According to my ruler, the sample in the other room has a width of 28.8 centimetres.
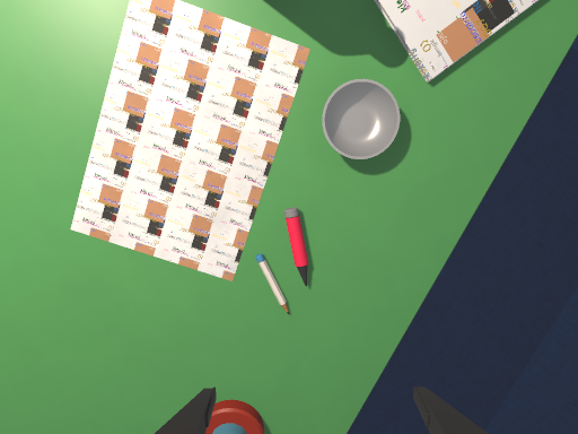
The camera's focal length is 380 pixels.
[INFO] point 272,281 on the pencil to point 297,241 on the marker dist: 6.3 centimetres.
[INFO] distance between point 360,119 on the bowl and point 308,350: 30.4 centimetres.
